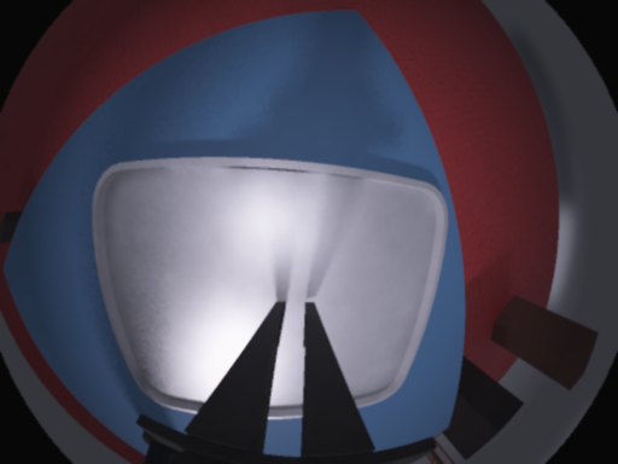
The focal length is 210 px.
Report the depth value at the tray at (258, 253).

14.1 centimeters

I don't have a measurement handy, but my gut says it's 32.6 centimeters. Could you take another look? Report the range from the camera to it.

14.1 centimeters

